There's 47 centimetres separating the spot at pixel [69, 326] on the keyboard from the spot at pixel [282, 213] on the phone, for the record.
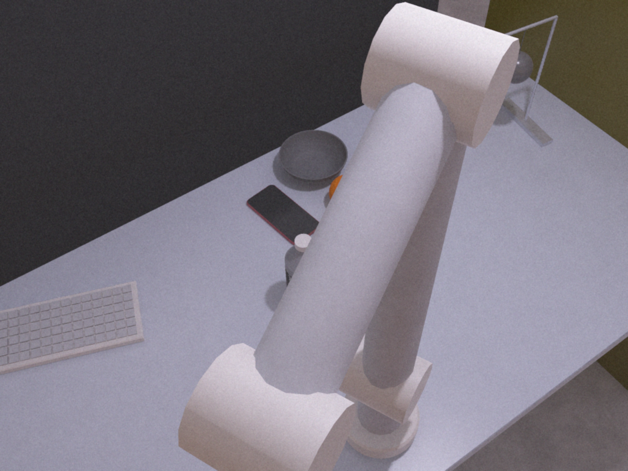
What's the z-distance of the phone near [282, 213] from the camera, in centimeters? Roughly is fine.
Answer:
146 centimetres
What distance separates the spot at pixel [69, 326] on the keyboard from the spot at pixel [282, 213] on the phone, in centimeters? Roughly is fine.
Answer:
47 centimetres
